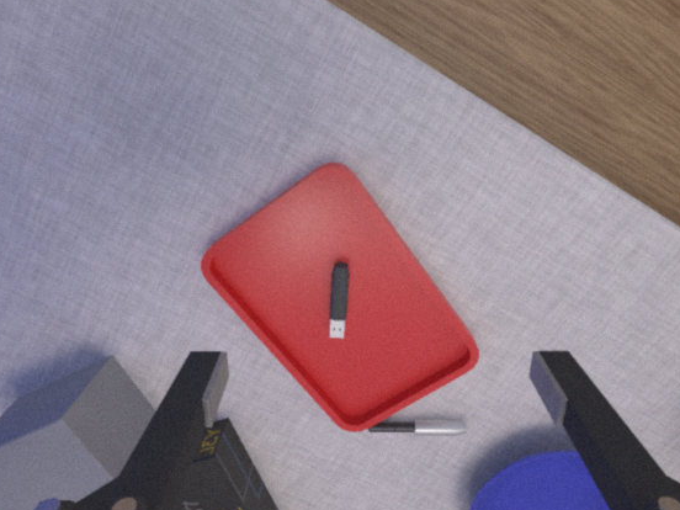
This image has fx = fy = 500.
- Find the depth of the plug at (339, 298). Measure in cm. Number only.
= 28.1
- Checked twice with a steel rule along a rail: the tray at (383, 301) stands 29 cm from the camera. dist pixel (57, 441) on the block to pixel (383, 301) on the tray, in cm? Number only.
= 18.7
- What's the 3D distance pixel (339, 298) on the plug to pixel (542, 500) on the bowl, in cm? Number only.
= 20.9
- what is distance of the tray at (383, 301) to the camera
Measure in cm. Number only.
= 29
